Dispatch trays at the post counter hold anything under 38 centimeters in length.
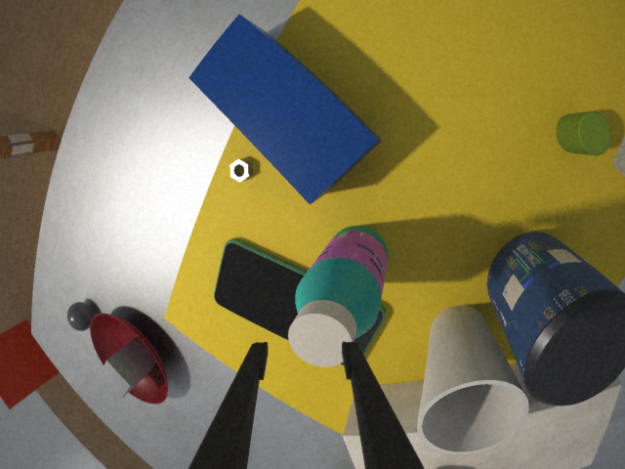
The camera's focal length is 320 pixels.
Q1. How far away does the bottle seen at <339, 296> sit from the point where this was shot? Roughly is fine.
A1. 15 centimeters

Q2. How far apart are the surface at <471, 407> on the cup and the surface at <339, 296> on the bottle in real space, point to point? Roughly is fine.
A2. 14 centimeters

